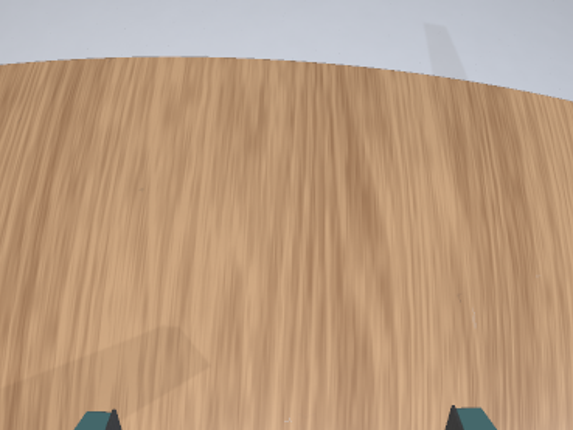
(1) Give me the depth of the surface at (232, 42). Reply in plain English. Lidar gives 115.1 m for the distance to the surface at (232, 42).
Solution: I think there's been a mix-up: it looks like 115.1 centimeters, not 115.1 m.
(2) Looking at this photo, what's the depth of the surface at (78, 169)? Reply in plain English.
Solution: Maybe 19.9 centimeters.
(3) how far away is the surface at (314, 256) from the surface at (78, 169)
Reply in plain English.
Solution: About 10.3 centimeters apart.
